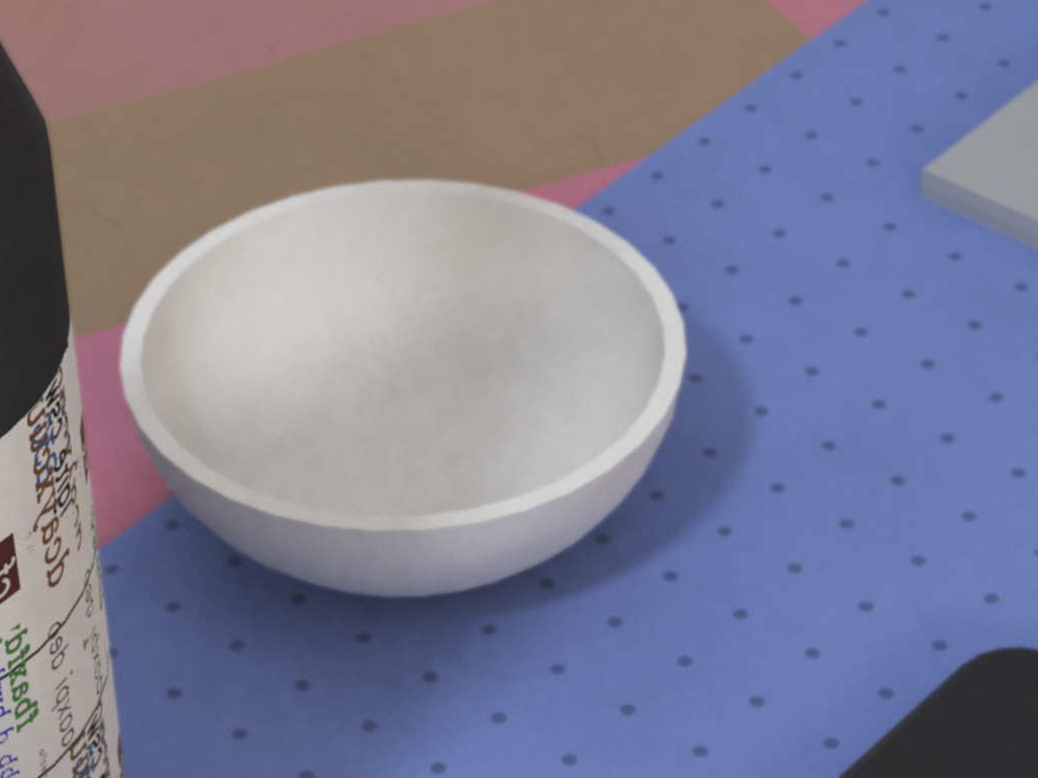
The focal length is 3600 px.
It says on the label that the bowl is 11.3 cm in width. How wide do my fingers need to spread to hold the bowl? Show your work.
Real size ~ 11.3 cm (your figure)
There's nothing to calculate: the width is 11.3 cm.
